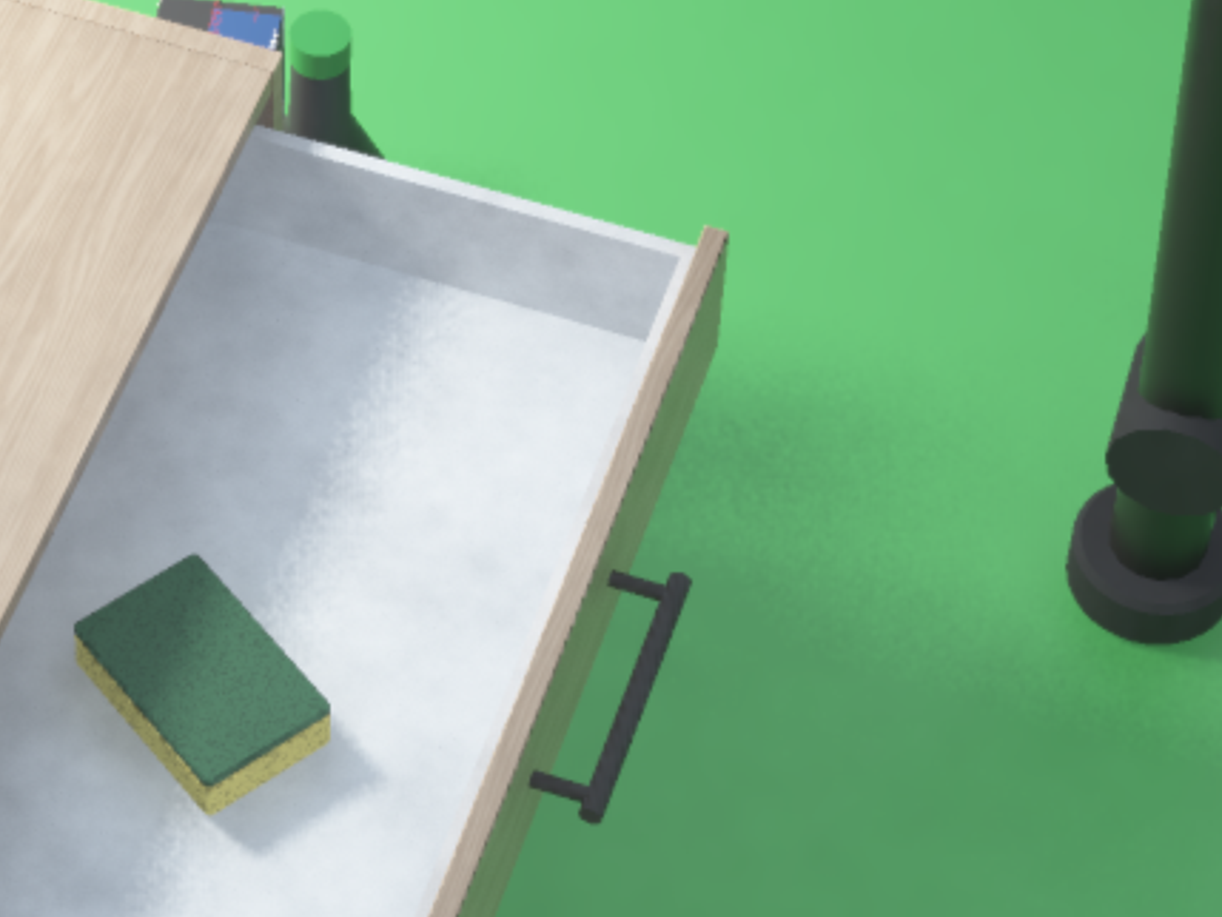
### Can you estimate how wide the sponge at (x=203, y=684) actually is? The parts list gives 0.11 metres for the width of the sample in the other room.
0.07 metres

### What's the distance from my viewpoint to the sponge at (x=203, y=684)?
2.11 metres

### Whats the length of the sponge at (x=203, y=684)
0.11 metres

